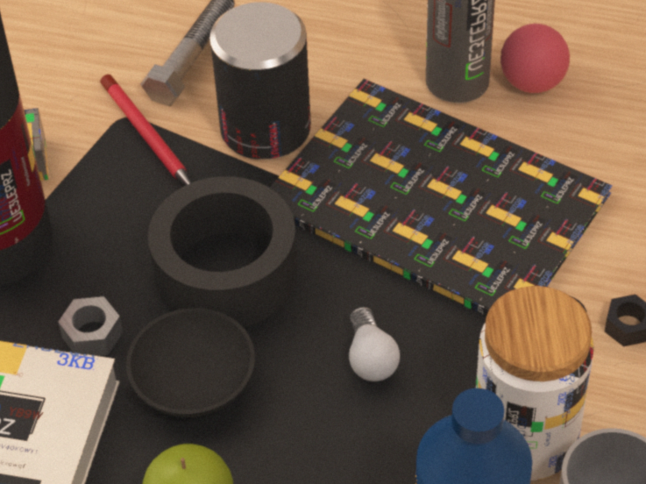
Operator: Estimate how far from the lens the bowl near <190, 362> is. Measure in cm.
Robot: 119.9
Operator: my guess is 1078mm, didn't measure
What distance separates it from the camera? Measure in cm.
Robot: 119.9
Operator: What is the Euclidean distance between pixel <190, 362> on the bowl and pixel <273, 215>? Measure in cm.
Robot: 12.5
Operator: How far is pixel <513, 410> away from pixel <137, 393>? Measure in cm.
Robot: 26.8
